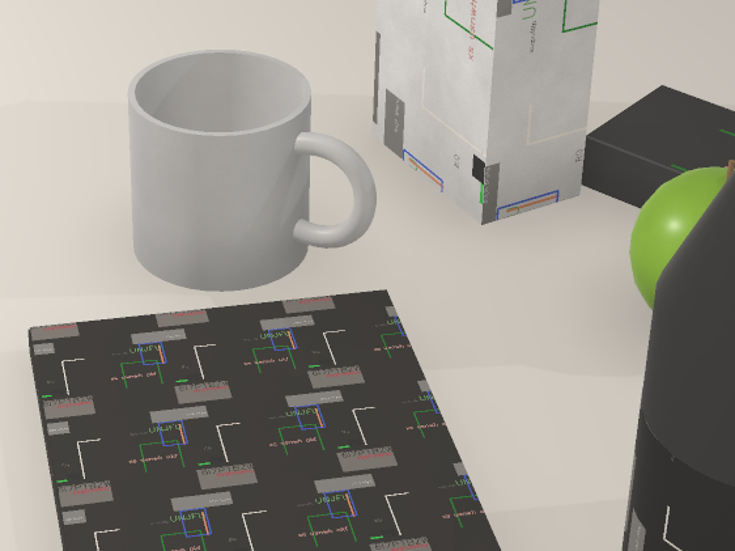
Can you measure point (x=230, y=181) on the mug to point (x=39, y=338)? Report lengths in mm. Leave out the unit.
104

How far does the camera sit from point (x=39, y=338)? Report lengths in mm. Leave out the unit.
839

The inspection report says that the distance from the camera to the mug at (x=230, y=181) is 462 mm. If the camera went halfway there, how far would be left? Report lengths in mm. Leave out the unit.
231

